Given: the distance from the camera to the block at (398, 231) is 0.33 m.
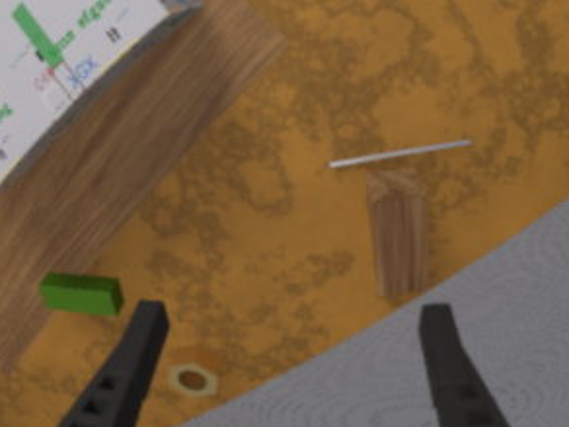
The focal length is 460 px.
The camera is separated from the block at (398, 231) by 0.33 m.
